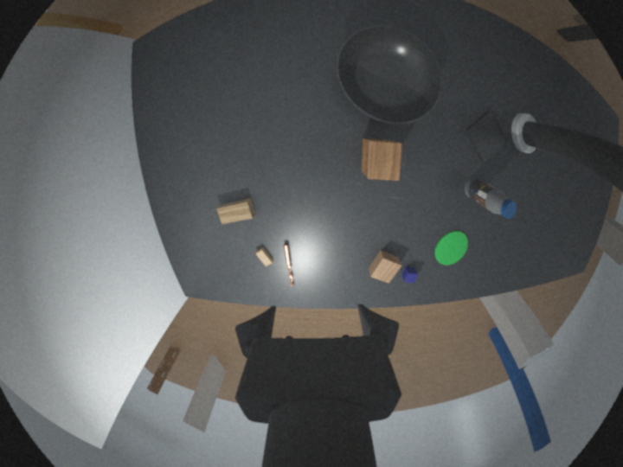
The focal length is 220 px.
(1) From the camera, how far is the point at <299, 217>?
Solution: 0.425m
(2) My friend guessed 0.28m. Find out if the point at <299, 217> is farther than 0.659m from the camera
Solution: no
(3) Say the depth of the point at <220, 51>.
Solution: 0.278m
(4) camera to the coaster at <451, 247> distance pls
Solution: 0.42m
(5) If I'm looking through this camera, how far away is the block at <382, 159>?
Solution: 0.291m
